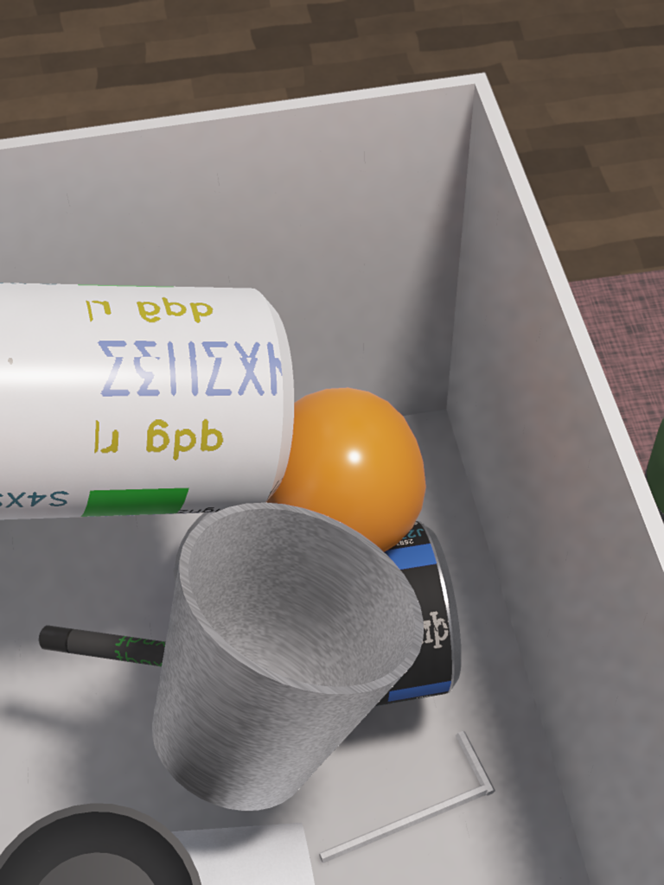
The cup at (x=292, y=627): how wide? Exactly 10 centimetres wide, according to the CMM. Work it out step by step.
Physical size ~ 10.0 cm (as stated)
No estimate is needed, so the answer is 10.0 cm.
